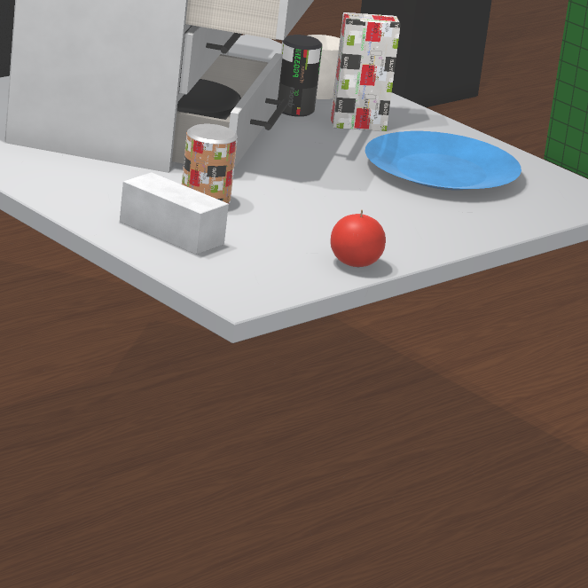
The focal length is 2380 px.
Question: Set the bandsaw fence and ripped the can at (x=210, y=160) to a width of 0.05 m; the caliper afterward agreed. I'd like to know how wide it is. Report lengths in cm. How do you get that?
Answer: Real size = 5.0 cm (from the question)
There's nothing to calculate: the width is 5.0 cm.
